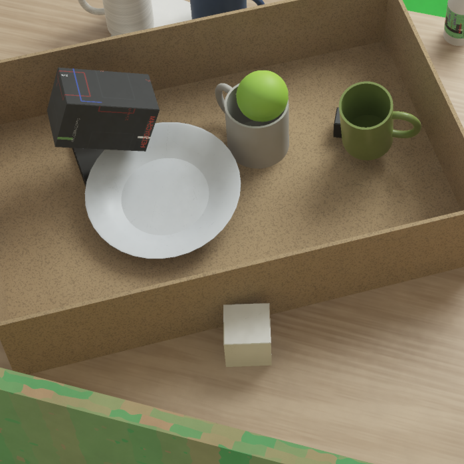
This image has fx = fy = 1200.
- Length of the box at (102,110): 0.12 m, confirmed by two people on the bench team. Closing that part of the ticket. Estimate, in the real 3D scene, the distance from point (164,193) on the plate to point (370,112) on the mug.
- 0.25 m
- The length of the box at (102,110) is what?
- 0.12 m
